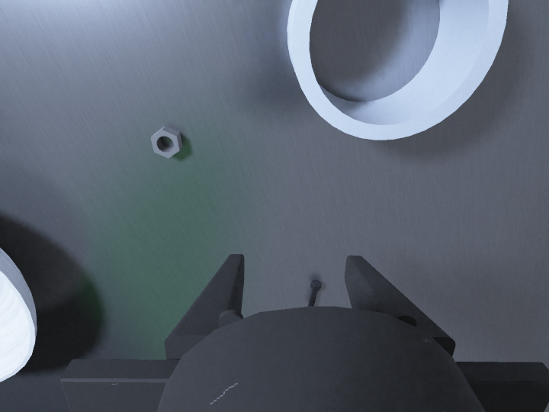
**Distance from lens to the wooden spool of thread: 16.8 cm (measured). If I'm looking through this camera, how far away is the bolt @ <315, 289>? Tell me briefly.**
Roughly 27.4 cm from the viewpoint.

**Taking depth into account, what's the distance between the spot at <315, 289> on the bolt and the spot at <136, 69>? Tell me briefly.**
About 19.8 cm apart.

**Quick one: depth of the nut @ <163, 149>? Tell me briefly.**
Depth: 21.8 cm.

